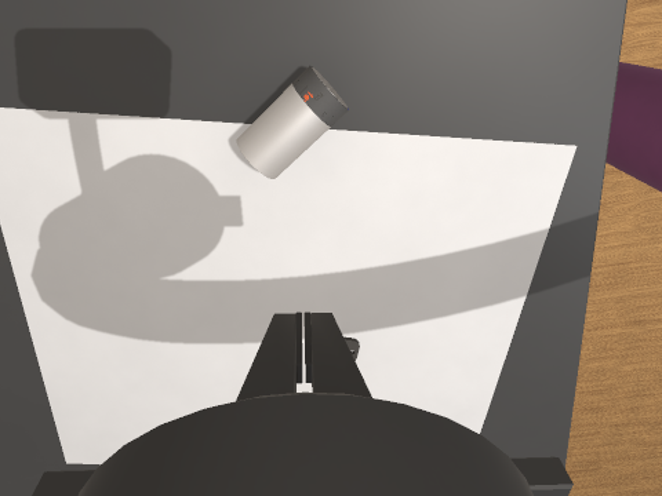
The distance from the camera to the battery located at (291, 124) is 25.5 cm.
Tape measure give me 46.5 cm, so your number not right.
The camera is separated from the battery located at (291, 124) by 46.5 cm.
